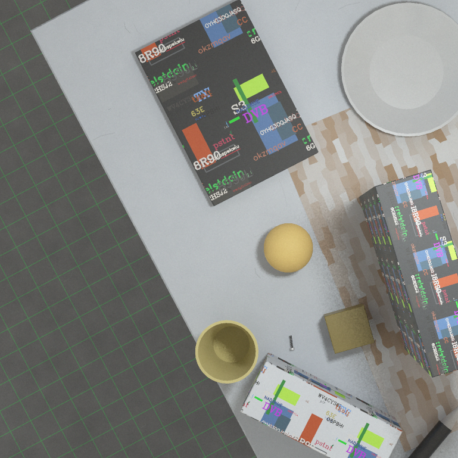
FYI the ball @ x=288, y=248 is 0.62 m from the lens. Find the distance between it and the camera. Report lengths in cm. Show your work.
Depth = 62.0 cm (given)
There's nothing to calculate: the depth is 62.0 cm.
